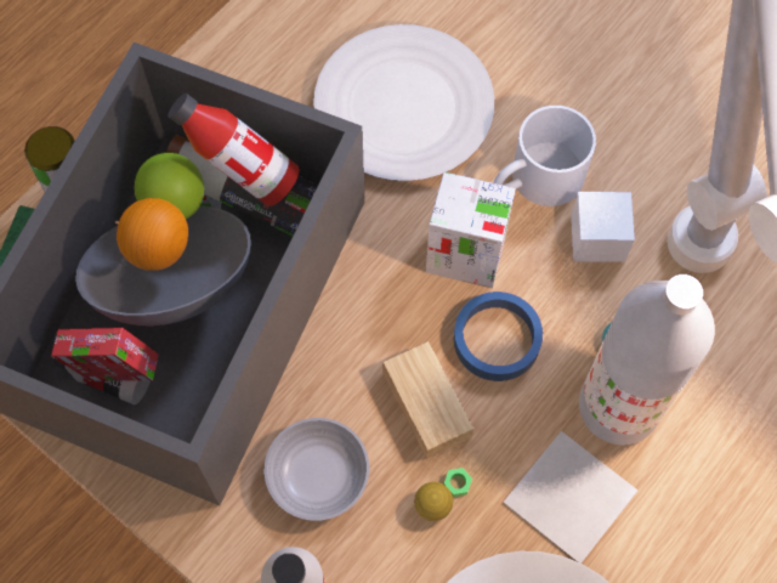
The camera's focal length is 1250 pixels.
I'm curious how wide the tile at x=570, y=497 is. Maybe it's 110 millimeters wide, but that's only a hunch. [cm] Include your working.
Depth ≈ 128.9 cm
Endpoints: (533, 466), (608, 526)
Size in pixels = √((608 - 533)² + (526 - 466)²) = 96 px
Physical size = depth × size in pixels / focal length = 128.9 × 96 / 1250 = 9.9 cm
